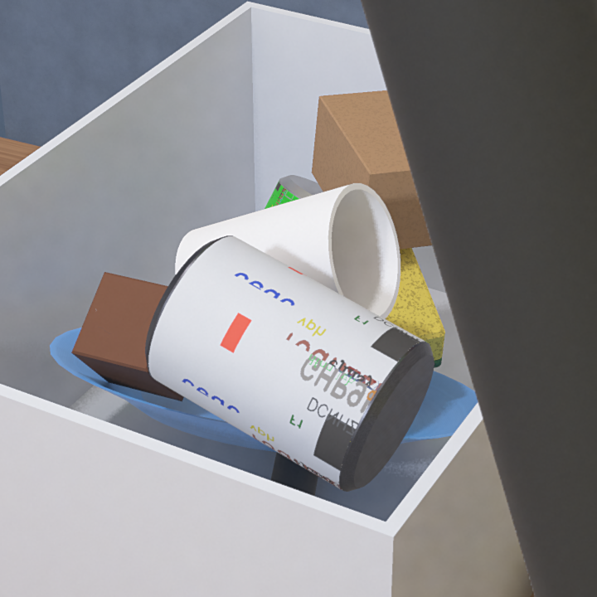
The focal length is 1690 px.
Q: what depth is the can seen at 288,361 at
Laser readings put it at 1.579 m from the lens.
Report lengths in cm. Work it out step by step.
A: Distance = 157.9 cm (from the question)
No estimate is needed, so the answer is 157.9 cm.
